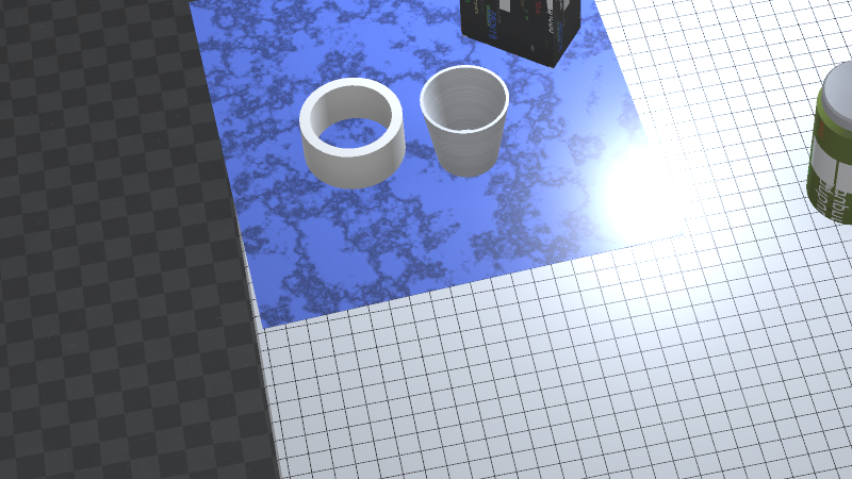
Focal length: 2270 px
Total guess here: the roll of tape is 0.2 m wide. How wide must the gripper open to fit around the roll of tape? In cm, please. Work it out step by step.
Distance from the camera ~ 208.4 cm
Endpoints: (302, 138), (402, 128)
Span in pixels = sqrt((402 - 302)**2 + (138 - 128)**2) = 100 px
Actual span = distance from the camera * span in pixels / focal length = 208.4 * 100 / 2270 = 9.2 cm
